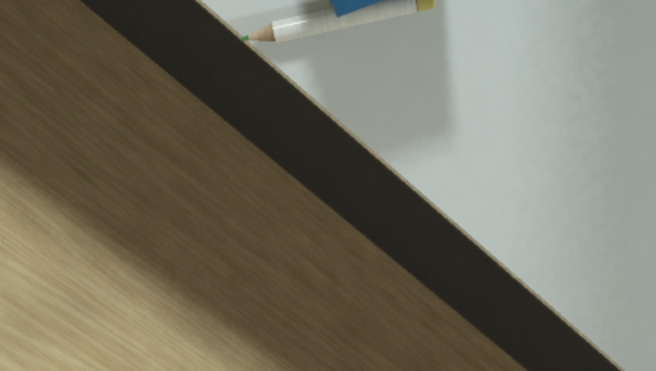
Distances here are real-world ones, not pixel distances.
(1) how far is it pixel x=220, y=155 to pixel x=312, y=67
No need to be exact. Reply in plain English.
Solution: My estimate is 68 cm.
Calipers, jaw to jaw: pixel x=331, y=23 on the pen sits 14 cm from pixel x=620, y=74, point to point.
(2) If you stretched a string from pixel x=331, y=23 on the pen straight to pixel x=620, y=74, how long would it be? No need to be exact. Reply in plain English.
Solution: Based on your figure, 14 cm.
